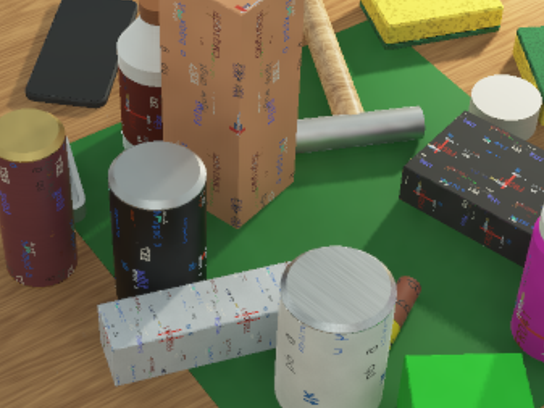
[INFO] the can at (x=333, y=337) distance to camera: 86.2 cm.
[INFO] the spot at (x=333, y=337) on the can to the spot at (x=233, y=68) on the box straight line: 21.1 cm.
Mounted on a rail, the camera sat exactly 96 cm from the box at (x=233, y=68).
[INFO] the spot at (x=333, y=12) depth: 126.5 cm.
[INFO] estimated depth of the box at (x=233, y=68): 96 cm.
